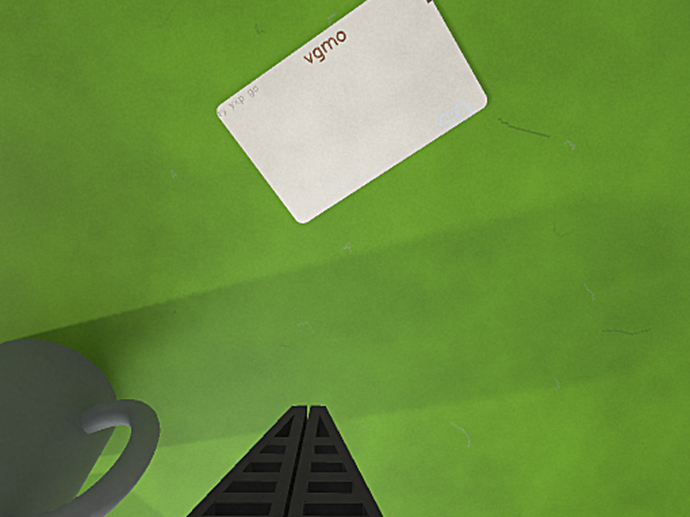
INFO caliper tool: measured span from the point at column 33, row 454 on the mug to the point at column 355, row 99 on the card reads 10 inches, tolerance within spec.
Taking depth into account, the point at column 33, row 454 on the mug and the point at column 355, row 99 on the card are 10 inches apart.
